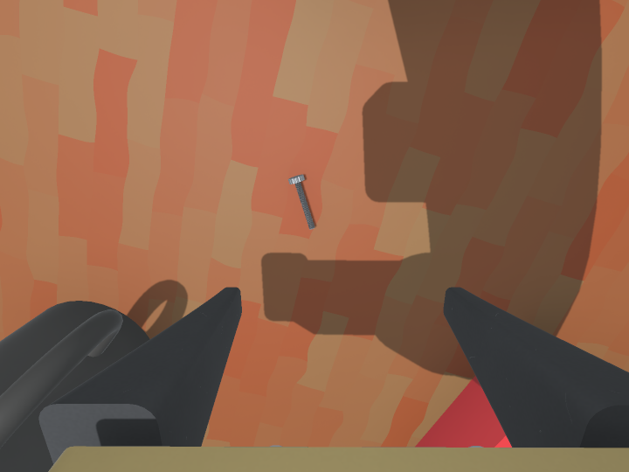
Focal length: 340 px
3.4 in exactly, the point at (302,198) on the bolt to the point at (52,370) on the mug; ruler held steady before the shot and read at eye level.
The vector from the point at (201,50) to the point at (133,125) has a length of 1.4 in.
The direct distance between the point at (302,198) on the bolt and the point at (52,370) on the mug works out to 3.4 in.
